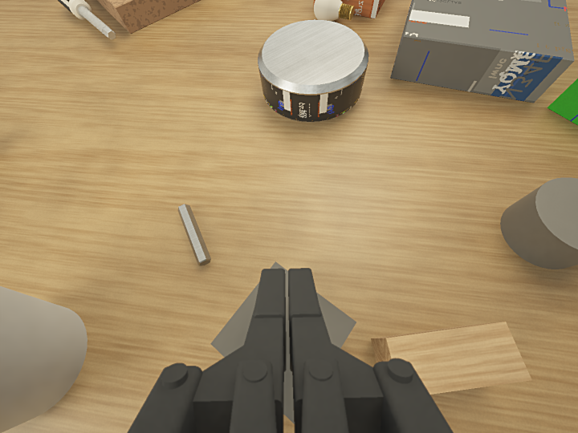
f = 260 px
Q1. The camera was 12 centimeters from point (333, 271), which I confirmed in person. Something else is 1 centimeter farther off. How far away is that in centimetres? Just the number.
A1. 13

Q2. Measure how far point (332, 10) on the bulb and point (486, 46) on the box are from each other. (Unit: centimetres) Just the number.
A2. 10

